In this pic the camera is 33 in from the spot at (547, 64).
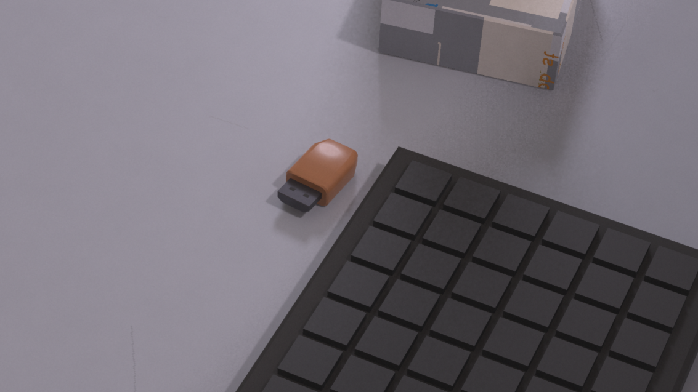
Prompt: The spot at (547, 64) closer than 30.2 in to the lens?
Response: no

